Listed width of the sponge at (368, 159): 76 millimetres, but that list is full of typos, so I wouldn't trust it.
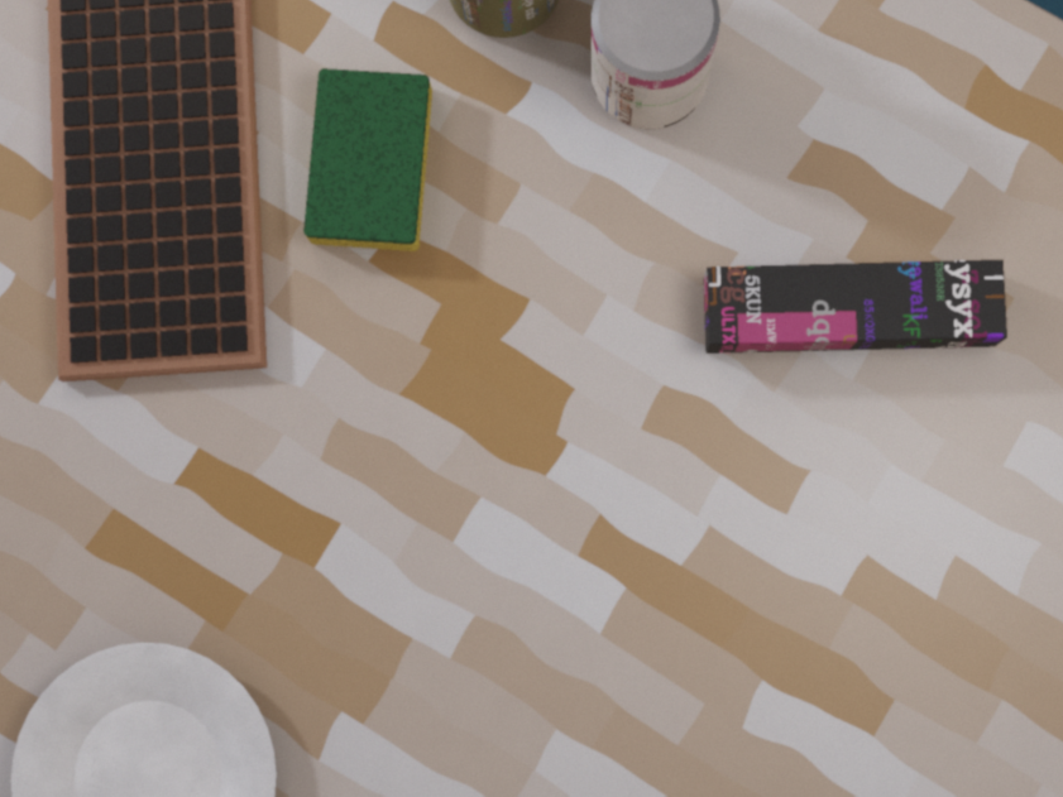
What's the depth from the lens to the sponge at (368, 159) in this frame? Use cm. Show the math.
True span ≈ 7.2 cm
Edge pixels: (311, 154), (425, 164)
Span in the image = √((425 - 311)² + (164 - 154)²) = 114 px
Focal length ≈ 1810 px
Distance = focal length · true span / span in the image = 1810 · 7.2 / 114 = 114.3 cm
